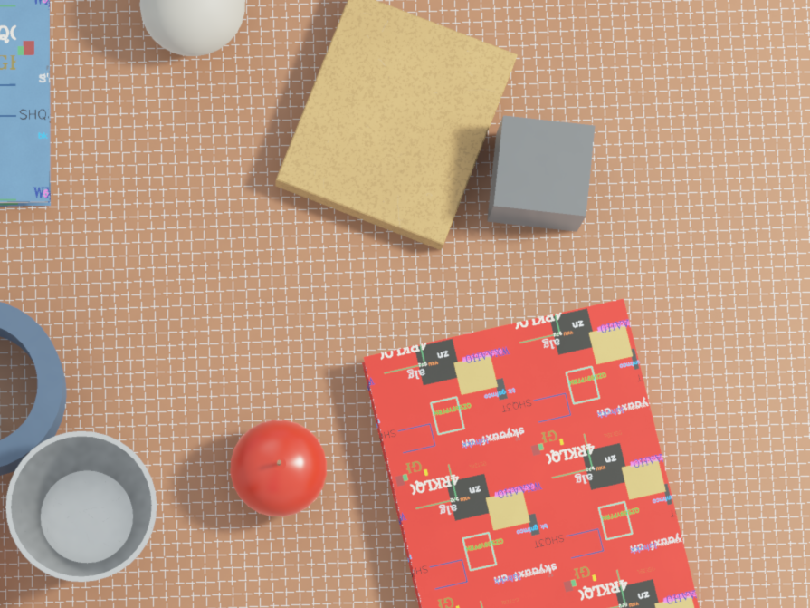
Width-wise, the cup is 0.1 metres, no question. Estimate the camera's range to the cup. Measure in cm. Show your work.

True size: about 10.0 cm, as given
Edges: (6, 506), (156, 506)
Size in the image = 156 - 6 = 150 px
Focal length: about 3440 px
Depth = focal length * true size / size in the image = 3440 * 10.0 / 150 = 229.3 cm
